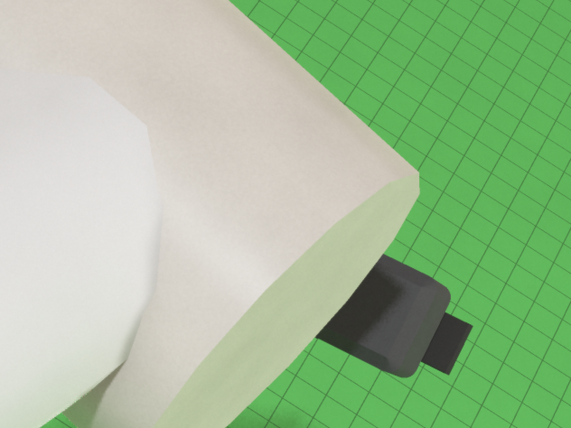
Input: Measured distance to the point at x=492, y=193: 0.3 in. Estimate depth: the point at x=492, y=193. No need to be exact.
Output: About 55 in, going by the photo. Is 0.3 in a typo?
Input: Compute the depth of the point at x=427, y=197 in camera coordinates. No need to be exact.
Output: 54 in
